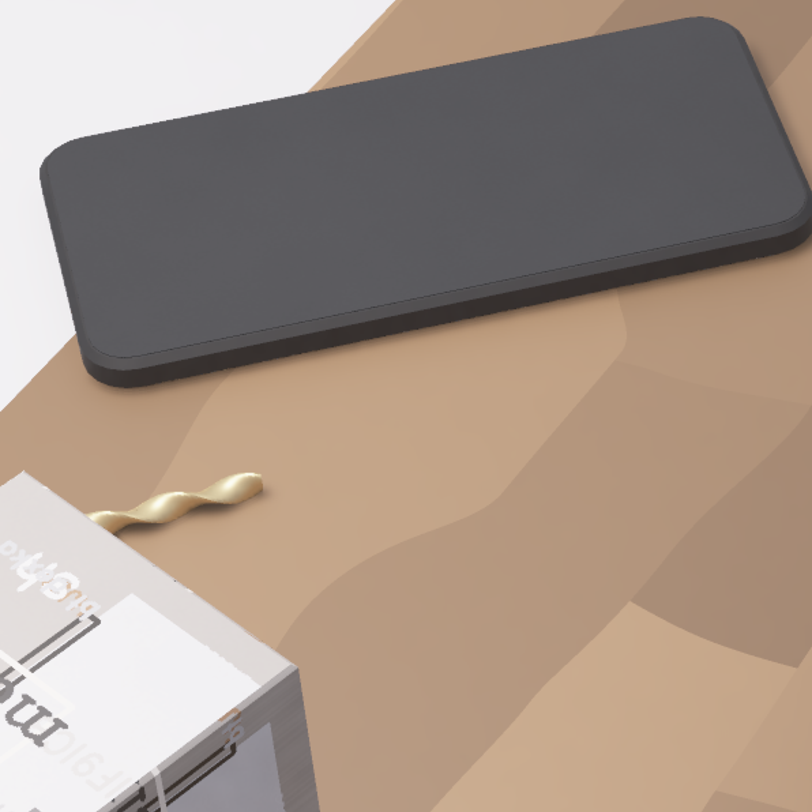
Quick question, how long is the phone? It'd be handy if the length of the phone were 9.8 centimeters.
The longest visible dimension of the phone is 15.5 centimeters.
